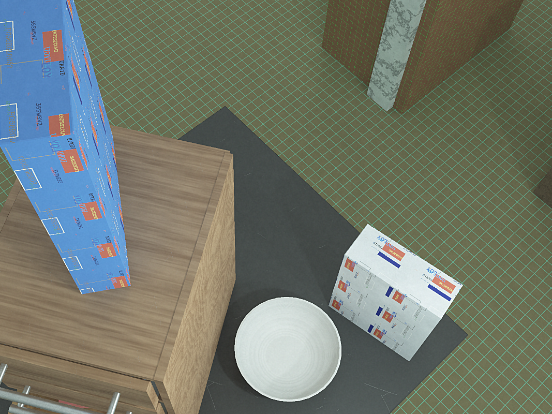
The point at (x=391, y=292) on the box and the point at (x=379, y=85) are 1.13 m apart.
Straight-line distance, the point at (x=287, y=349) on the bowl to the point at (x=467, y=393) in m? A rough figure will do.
0.79 m.

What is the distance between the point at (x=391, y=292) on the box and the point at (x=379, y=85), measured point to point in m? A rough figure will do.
1.13 m.

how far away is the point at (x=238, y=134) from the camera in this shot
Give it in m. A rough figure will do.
1.03 m.

